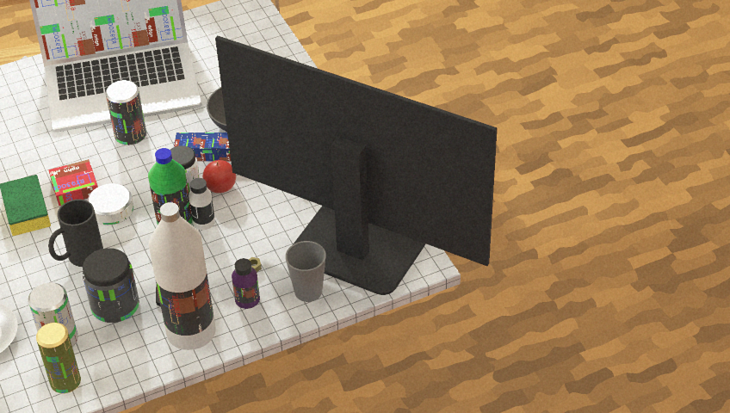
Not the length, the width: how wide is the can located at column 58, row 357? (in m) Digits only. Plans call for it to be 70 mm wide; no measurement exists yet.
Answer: 0.05
